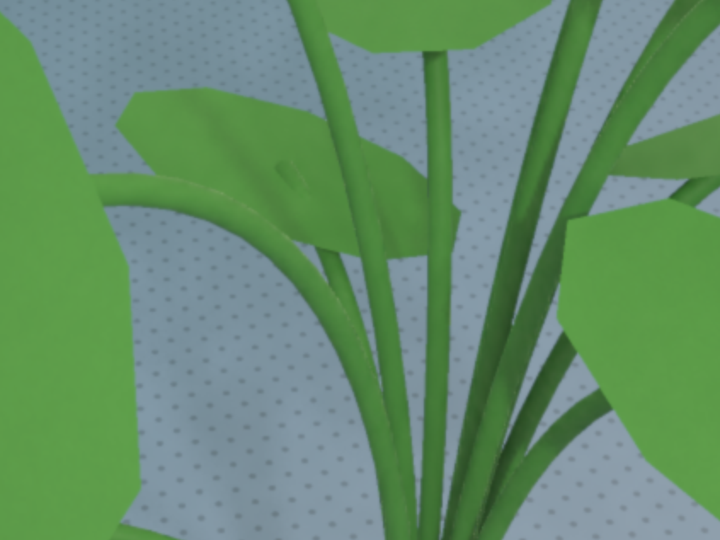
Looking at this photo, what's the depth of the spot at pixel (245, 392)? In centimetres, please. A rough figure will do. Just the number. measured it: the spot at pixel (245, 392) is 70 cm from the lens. 70
